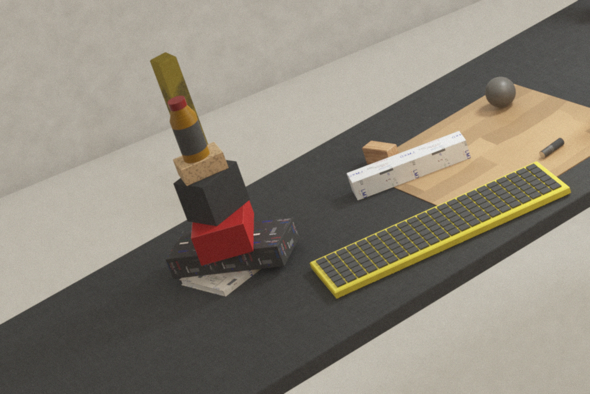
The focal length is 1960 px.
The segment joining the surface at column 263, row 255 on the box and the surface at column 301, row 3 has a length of 3.11 m.
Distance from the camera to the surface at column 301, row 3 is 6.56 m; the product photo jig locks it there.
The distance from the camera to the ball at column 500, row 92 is 3.7 m.
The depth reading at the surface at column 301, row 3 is 6.56 m.
